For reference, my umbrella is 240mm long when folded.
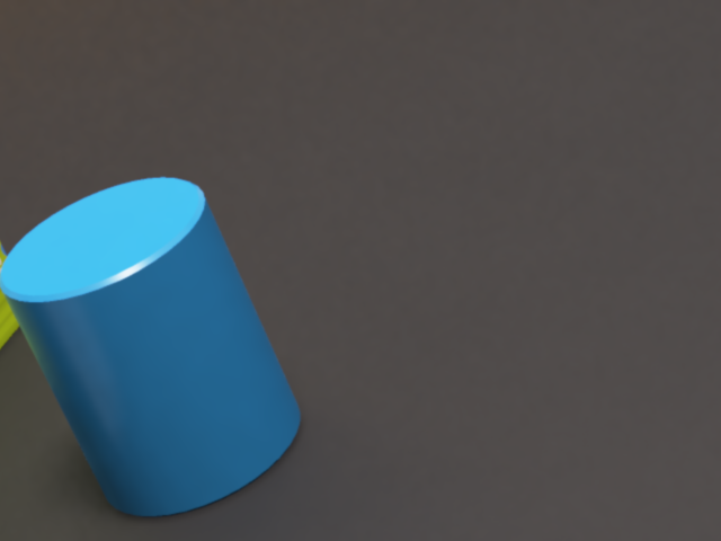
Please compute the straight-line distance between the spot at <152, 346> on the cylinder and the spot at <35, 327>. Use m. 0.031
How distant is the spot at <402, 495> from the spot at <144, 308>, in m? 0.079
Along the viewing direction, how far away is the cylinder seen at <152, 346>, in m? 0.595
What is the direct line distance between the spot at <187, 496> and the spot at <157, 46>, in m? 0.351
